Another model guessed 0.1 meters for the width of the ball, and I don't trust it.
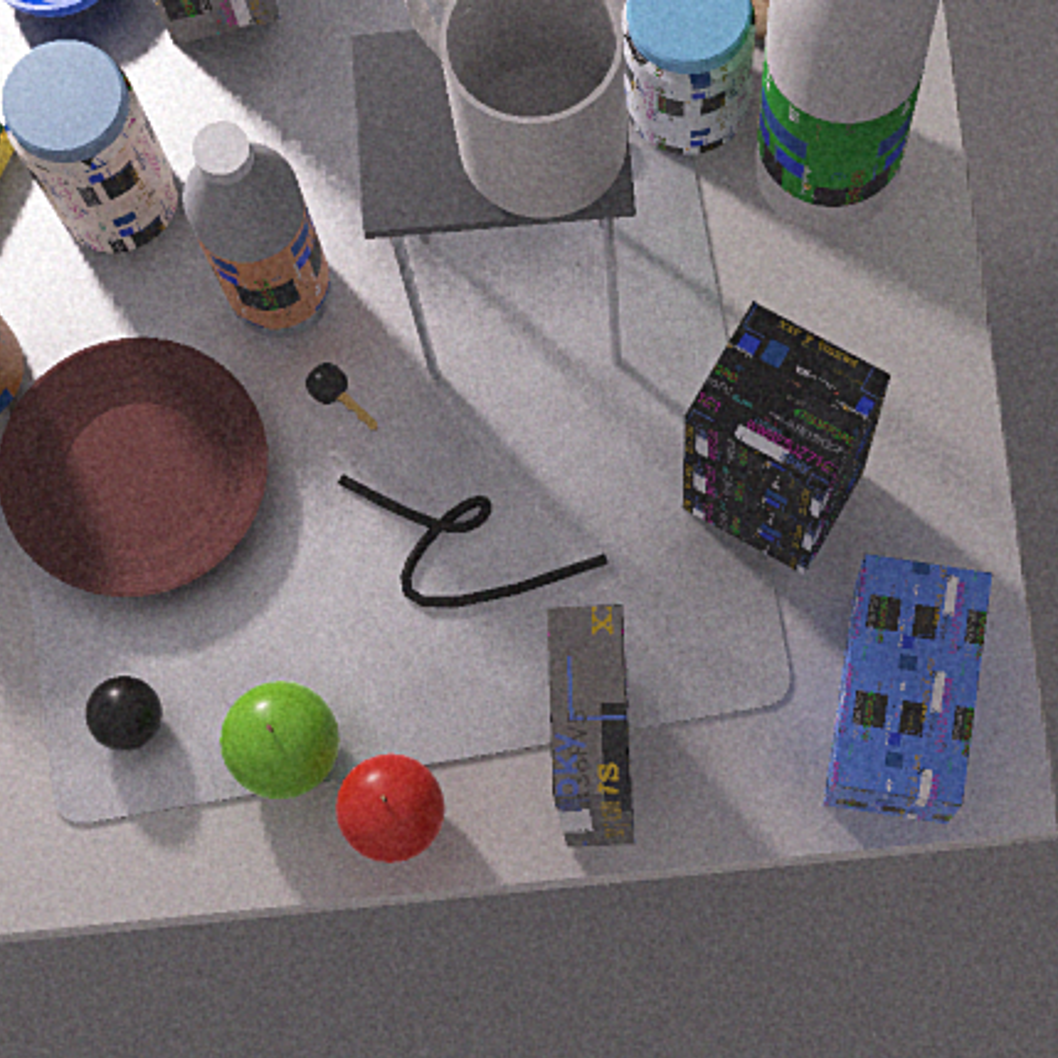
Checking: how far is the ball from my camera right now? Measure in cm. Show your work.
Actual size: about 4.0 cm
Endpoints: (87, 713), (161, 713)
Apparent size = 161 - 87 = 74 px
Focal length: about 2410 px
Distance = focal length * actual size / apparent size = 2410 * 4.0 / 74 = 130.3 cm
